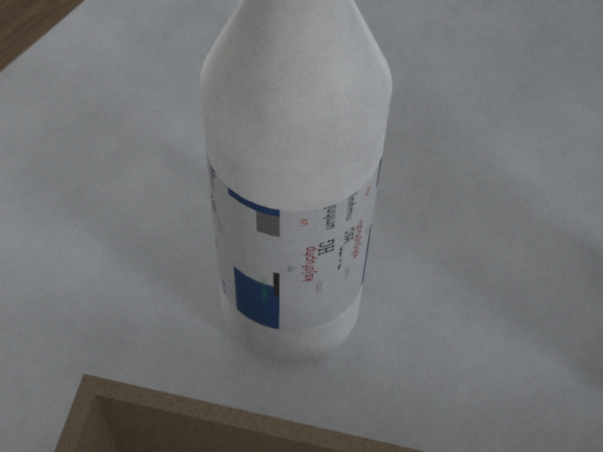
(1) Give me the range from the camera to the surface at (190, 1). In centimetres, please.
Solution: 67.2
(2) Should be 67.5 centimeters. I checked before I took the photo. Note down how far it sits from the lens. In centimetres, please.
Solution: 67.5
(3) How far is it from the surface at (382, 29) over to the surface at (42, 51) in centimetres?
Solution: 22.2
